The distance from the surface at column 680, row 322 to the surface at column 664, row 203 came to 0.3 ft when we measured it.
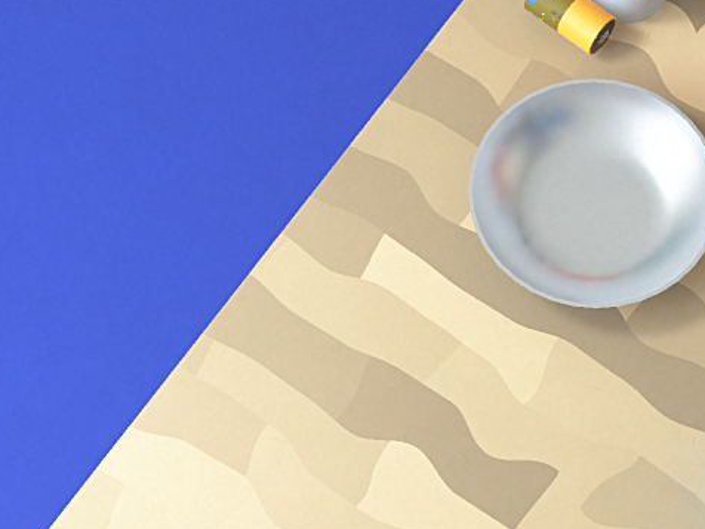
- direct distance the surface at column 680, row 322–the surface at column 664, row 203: 0.3 ft
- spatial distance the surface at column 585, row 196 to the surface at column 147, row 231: 3.4 ft
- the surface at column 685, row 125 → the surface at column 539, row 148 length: 0.4 ft
